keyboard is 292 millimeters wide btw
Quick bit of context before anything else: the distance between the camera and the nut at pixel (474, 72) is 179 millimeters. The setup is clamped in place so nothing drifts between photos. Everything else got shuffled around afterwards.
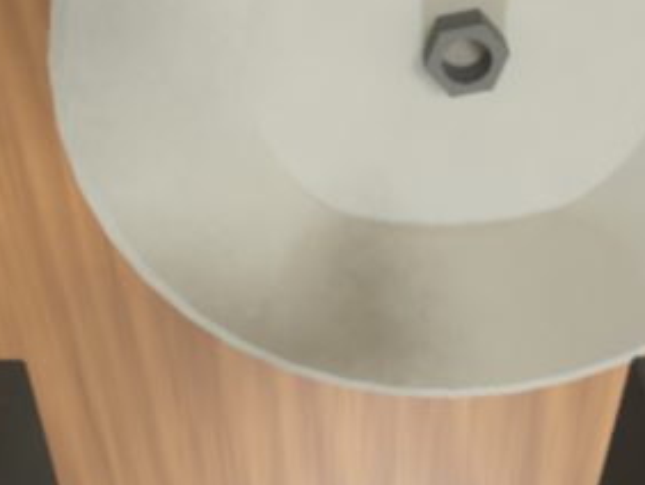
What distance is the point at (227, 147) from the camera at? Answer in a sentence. Measured from the camera, the point at (227, 147) is 192 millimeters away.
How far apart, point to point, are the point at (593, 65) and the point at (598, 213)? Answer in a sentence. As the crow flies, the point at (593, 65) to the point at (598, 213) is 37 millimeters.
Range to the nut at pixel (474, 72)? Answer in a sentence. The camera depth at the nut at pixel (474, 72) is 179 millimeters.
